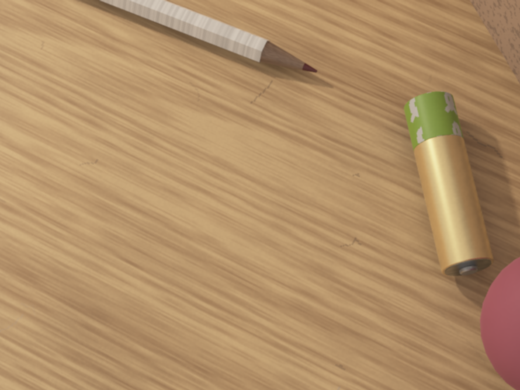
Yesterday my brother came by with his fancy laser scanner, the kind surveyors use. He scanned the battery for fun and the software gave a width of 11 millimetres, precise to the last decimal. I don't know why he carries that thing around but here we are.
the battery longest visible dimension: 41 millimetres
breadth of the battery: 11 millimetres
